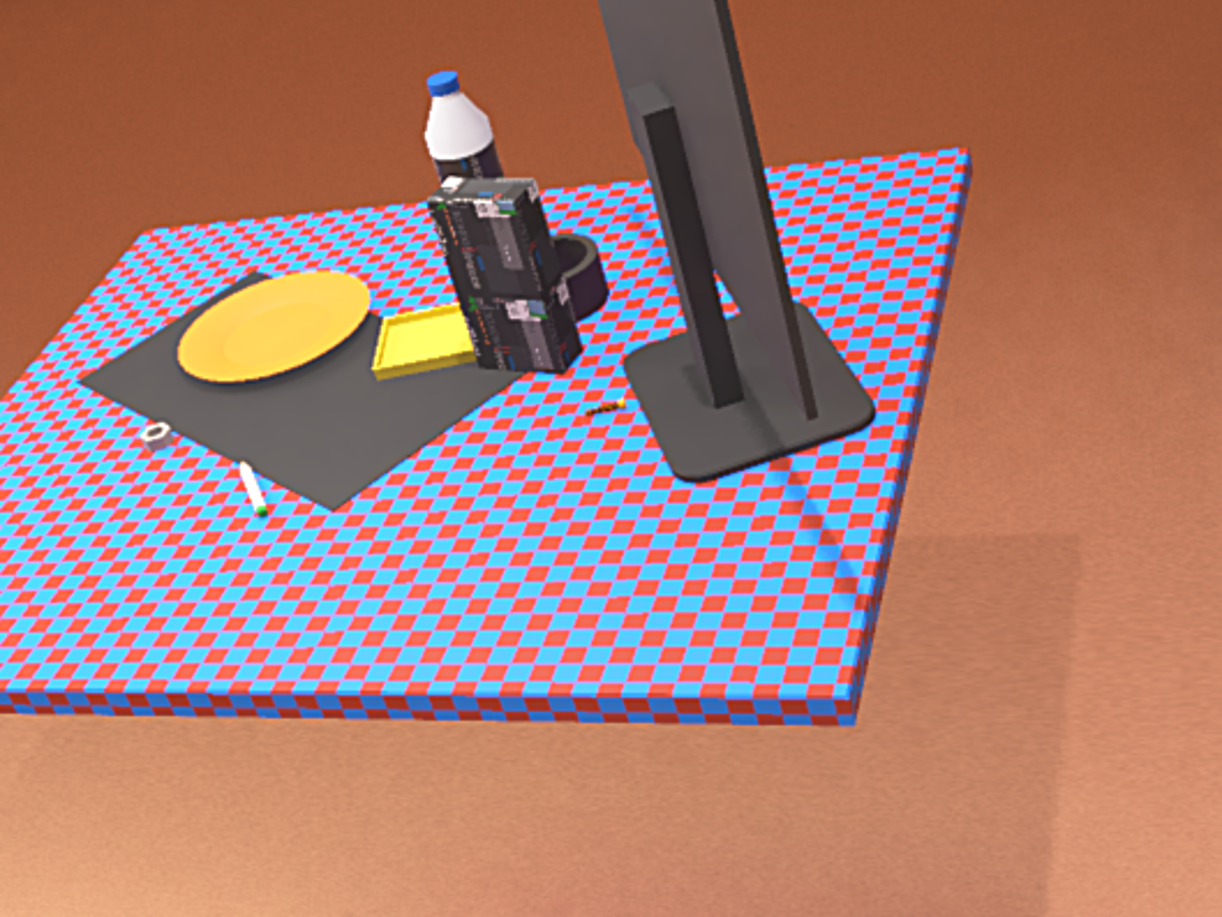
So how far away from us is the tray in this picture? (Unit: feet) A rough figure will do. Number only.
6

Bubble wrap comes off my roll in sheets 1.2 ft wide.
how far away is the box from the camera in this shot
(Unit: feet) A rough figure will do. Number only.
6

